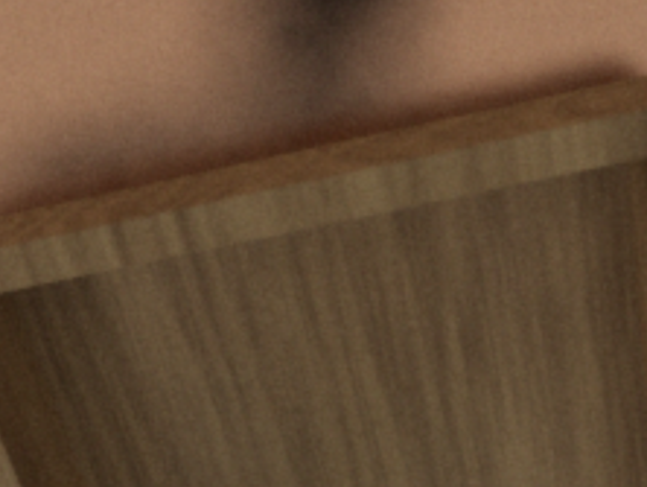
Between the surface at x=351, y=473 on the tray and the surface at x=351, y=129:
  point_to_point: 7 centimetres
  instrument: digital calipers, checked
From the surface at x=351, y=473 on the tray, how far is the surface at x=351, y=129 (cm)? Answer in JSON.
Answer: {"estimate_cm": 7}
